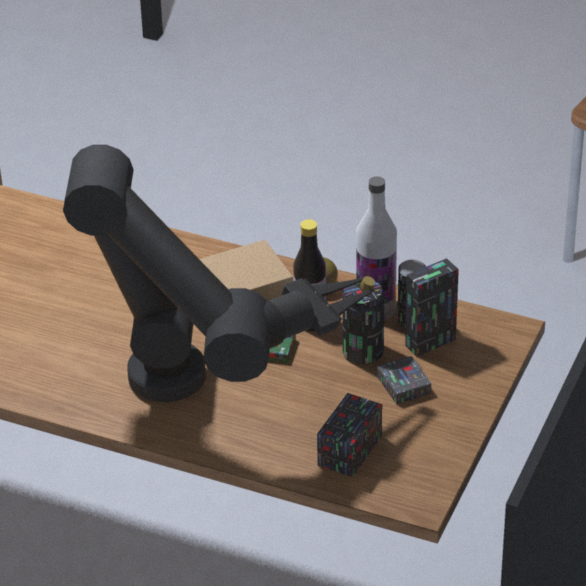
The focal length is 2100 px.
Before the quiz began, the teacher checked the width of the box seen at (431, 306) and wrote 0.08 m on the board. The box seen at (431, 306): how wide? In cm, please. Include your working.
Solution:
Actual size ≈ 8.0 cm, as given
There's nothing to calculate: the width is 8.0 cm.
